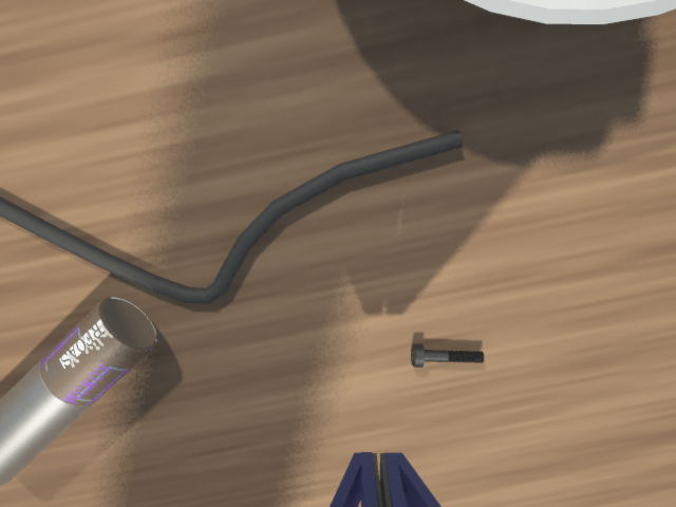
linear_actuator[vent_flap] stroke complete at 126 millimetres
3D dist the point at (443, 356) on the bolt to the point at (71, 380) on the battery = 113 millimetres.
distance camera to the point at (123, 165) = 153 millimetres.
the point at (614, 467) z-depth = 185 millimetres.
